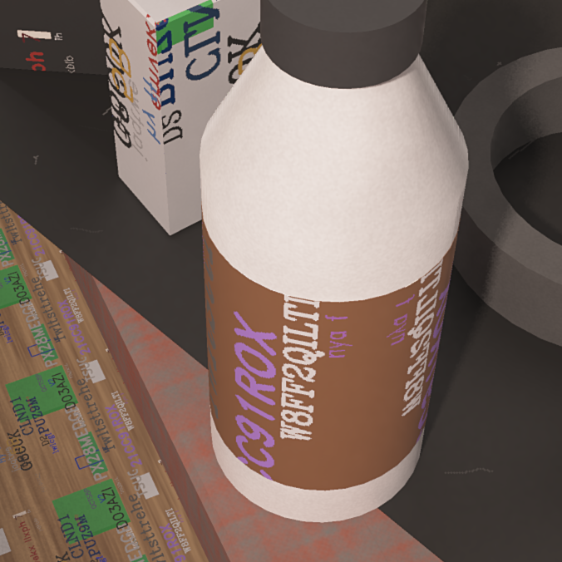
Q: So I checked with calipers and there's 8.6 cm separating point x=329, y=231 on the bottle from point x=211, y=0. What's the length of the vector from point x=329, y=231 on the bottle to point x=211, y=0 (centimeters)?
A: 8.6 cm
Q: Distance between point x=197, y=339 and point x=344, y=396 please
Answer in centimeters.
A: 6.8 cm
